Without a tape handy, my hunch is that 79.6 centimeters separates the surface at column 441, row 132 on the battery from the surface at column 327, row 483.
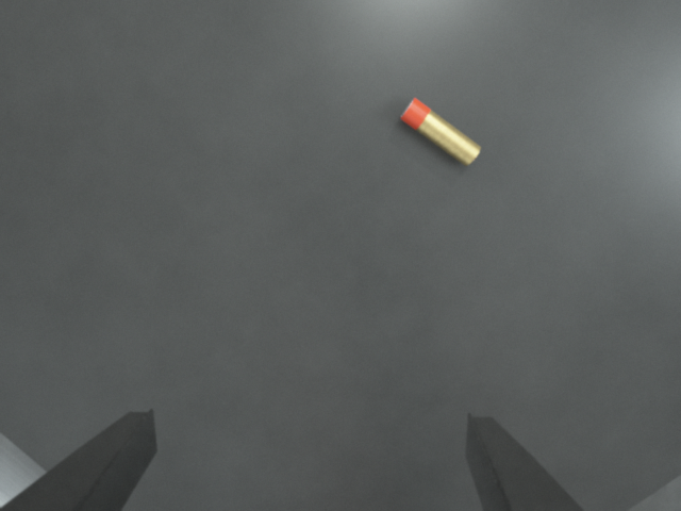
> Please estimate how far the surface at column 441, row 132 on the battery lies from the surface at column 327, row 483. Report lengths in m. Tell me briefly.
0.262 m
